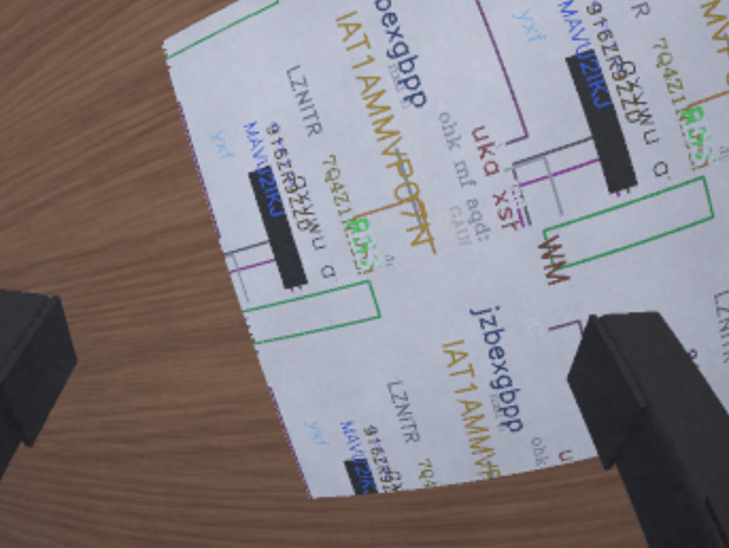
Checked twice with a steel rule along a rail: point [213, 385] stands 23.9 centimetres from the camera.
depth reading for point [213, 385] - 23.9 centimetres
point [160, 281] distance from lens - 23.5 centimetres
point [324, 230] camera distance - 20.7 centimetres
